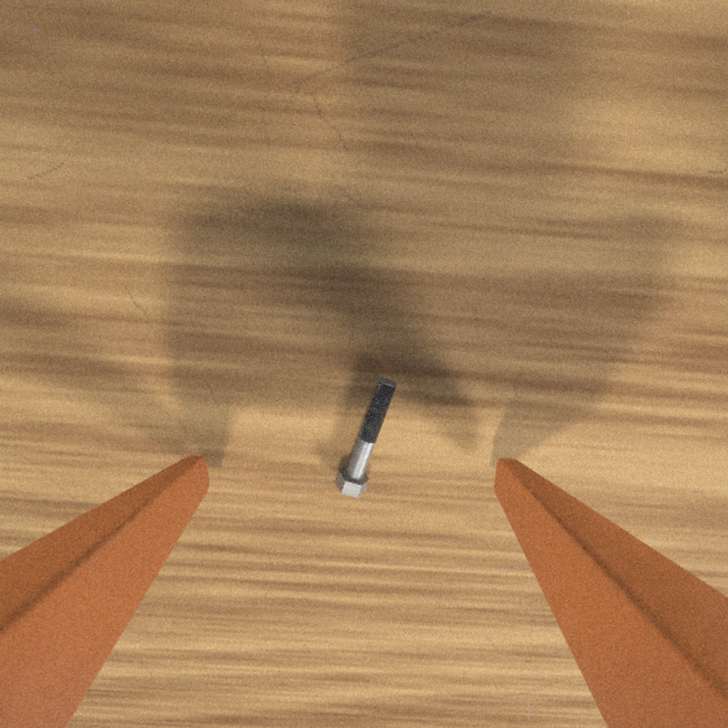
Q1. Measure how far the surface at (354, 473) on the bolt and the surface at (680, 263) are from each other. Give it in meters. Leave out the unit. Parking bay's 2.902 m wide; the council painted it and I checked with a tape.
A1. 0.114

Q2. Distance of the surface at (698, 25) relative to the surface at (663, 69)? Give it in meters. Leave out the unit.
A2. 0.011

